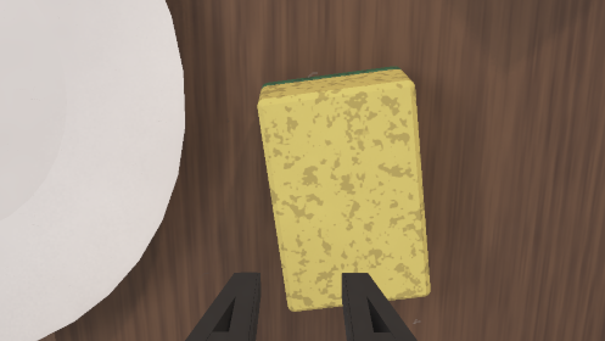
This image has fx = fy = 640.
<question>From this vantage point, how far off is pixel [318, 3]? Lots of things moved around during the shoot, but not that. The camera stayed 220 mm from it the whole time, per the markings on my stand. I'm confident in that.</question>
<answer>220 mm.</answer>
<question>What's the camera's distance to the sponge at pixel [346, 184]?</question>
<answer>211 mm.</answer>
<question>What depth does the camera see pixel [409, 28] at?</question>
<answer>223 mm.</answer>
